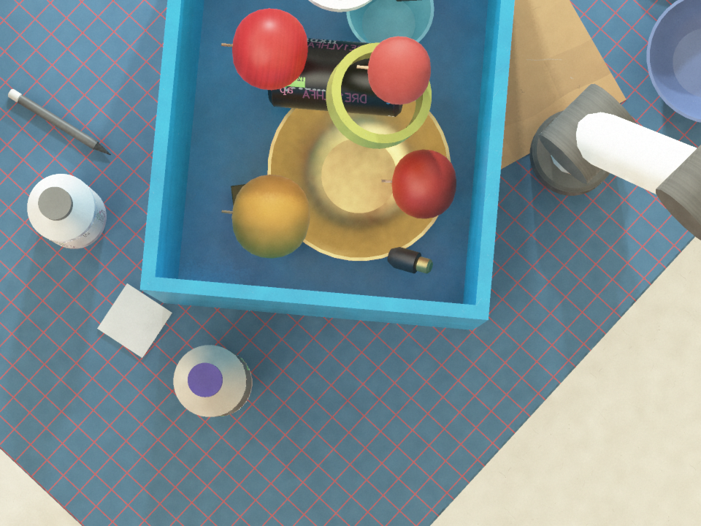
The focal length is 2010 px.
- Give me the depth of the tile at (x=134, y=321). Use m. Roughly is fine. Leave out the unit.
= 1.9
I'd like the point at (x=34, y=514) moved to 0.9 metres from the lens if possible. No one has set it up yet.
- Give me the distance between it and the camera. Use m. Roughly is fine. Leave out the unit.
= 2.6
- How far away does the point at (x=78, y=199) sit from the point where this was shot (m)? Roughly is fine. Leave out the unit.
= 1.8
